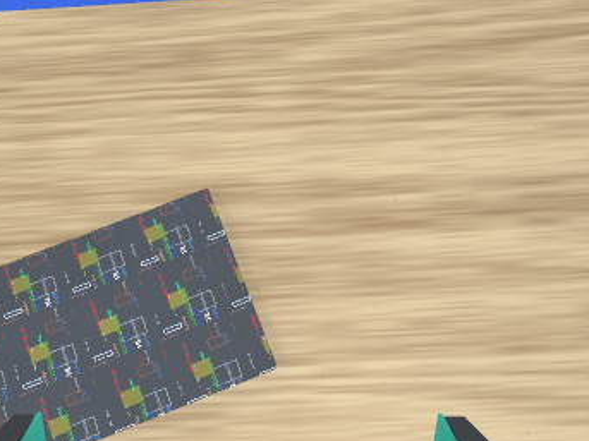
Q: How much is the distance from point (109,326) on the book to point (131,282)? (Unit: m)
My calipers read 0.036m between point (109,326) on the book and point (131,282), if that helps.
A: I'll go with the given 0.036m.
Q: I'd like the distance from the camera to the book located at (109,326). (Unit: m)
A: 0.364m.
